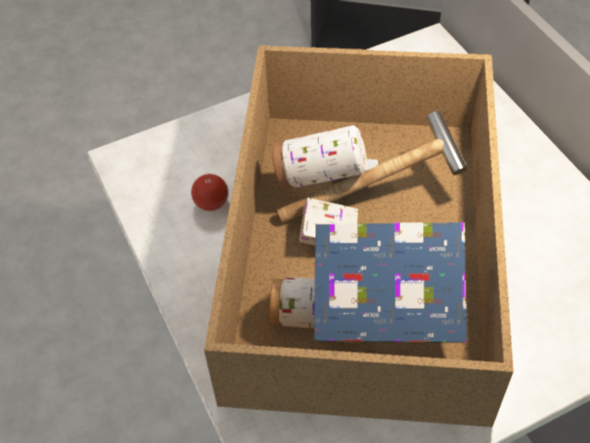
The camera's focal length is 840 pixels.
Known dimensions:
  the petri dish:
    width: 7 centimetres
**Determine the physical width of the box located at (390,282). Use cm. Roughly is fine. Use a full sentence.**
The box located at (390,282) has a width of 21 centimetres.

